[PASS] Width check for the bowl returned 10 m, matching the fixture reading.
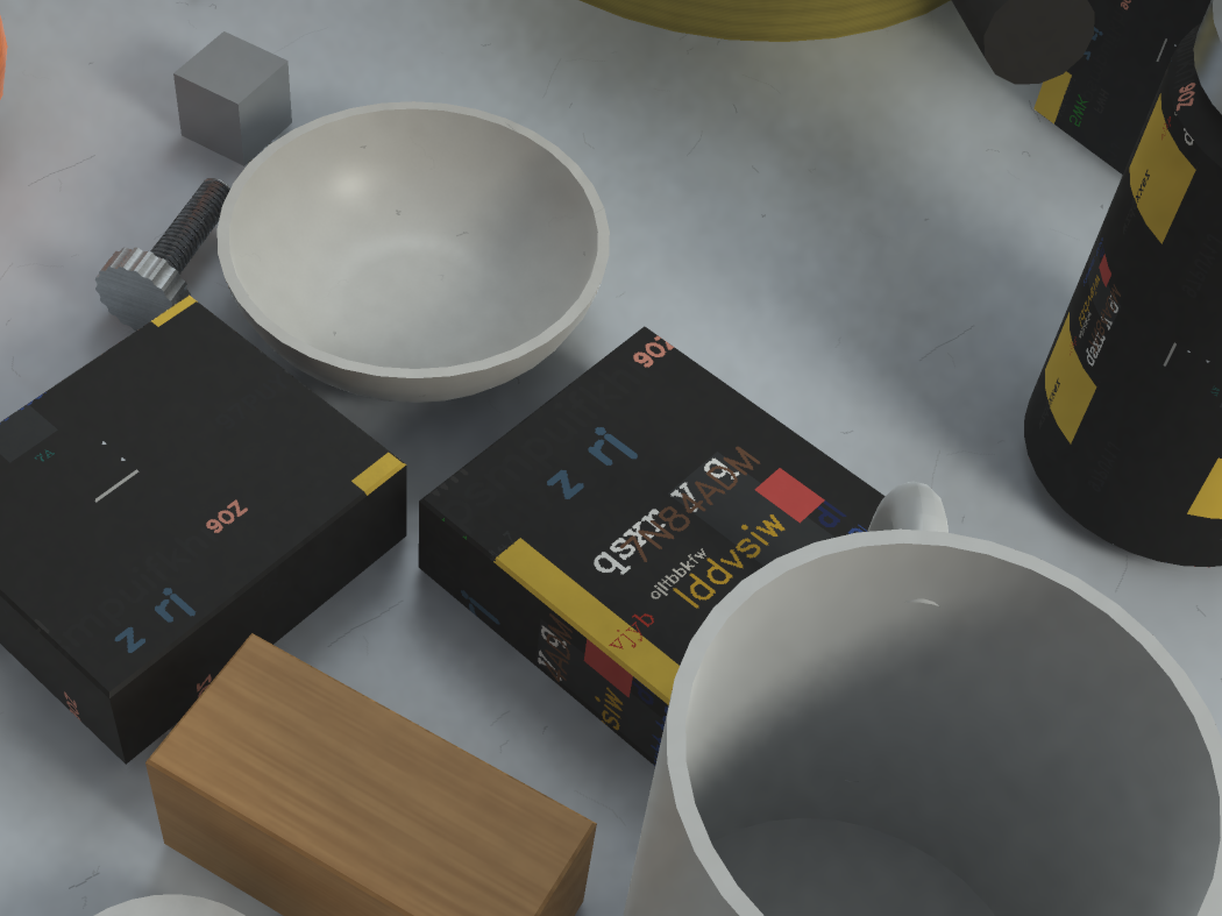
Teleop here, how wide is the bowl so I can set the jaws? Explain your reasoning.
10 m can't be right, so I'll go by the picture.
Depth ~ 45.3 cm
Endpoints: (218, 251), (608, 251)
Span in pixels = 608 - 218 = 390 px
Focal length ~ 1800 px
Physical span = depth * span in pixels / focal length = 45.3 * 390 / 1800 = 9.8 cm
